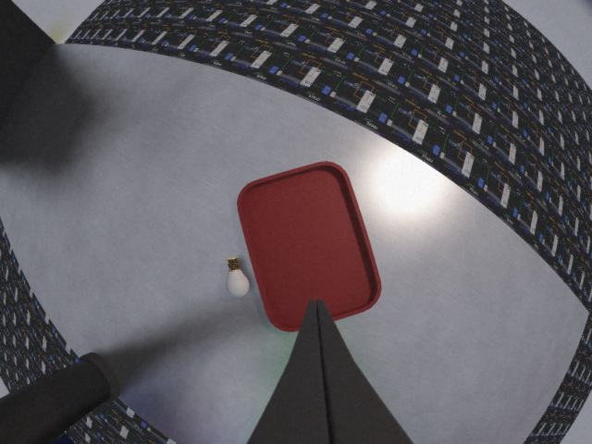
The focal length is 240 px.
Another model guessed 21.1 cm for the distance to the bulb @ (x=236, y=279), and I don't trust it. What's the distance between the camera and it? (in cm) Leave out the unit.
24
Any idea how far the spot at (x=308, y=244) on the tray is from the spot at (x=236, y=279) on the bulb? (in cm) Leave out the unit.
8.6
